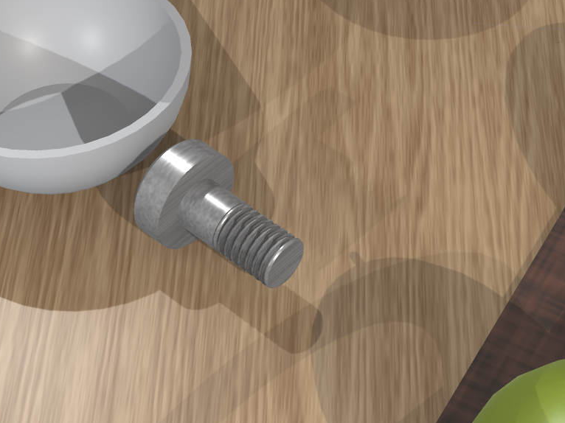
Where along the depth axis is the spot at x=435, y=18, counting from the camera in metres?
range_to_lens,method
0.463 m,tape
0.463 m
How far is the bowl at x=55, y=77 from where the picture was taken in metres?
about 0.436 m
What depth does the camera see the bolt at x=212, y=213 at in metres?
about 0.376 m
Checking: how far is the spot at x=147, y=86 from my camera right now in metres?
about 0.425 m
